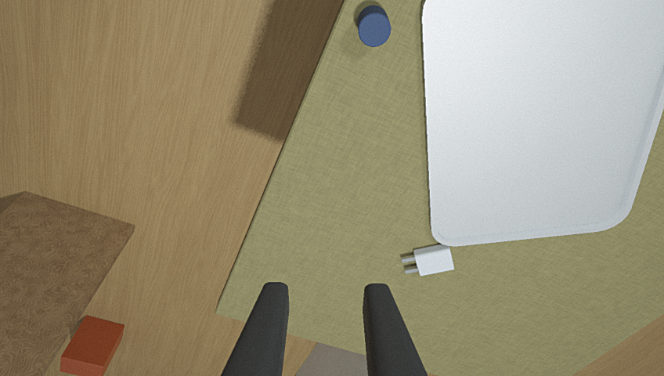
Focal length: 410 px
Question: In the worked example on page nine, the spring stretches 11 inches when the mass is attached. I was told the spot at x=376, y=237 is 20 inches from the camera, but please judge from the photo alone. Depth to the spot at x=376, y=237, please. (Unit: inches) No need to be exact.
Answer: About 21 inches

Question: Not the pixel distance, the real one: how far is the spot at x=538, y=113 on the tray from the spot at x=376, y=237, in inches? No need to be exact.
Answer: About 9 inches

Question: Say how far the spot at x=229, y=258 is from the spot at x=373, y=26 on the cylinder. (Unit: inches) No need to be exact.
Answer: About 54 inches

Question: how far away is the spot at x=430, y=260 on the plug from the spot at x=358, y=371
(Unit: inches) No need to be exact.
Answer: About 39 inches

